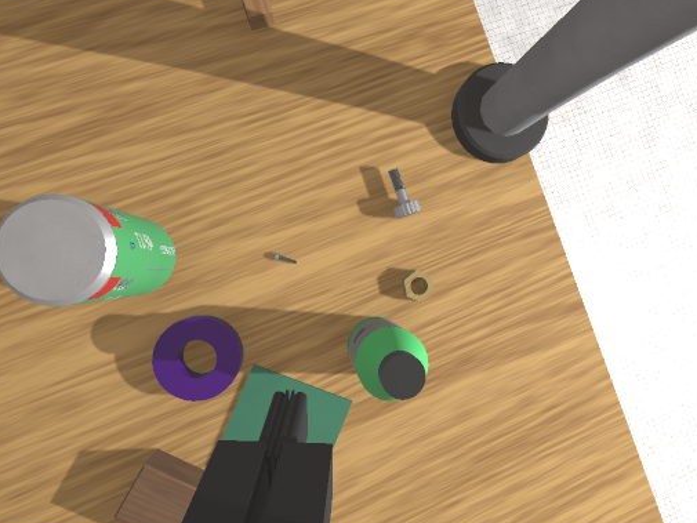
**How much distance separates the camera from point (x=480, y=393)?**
It's 15.8 in away.

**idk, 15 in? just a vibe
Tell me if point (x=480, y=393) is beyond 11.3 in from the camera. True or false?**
True

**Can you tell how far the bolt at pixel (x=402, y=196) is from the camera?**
I'd estimate 15.1 in.

